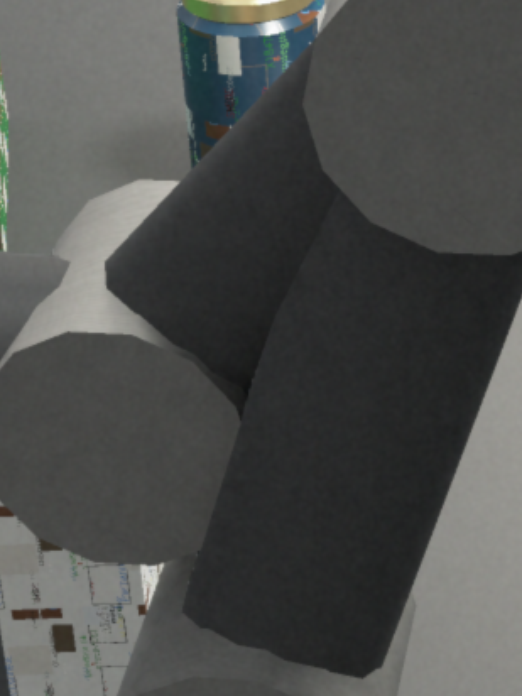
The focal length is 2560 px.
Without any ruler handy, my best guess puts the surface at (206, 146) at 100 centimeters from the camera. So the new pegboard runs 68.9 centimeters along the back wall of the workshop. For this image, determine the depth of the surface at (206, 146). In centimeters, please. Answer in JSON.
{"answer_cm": 149.6}
